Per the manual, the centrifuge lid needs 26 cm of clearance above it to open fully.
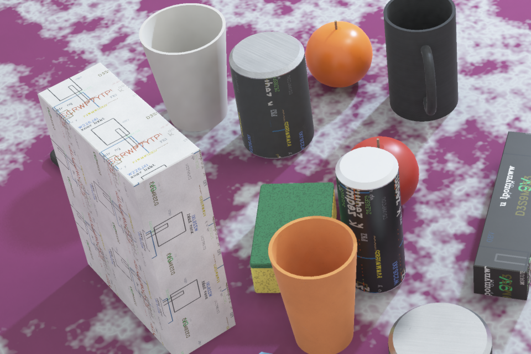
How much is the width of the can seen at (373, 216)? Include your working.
Depth ≈ 111.7 cm
Endpoints: (343, 222), (401, 218)
Size in the image = √((401 - 343)² + (222 - 218)²) = 58 px
Focal length ≈ 1310 px
Physical size = depth × size in the image / focal length = 111.7 × 58 / 1310 = 4.9 cm
